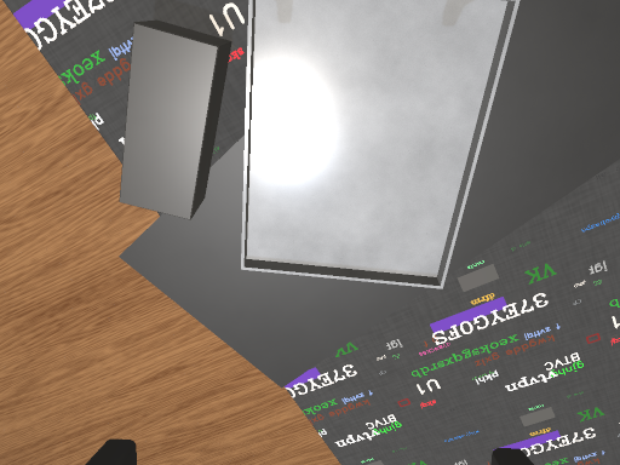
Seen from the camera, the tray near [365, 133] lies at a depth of 40 centimeters.
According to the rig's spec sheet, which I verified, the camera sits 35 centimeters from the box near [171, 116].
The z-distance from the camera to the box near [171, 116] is 35 centimeters.
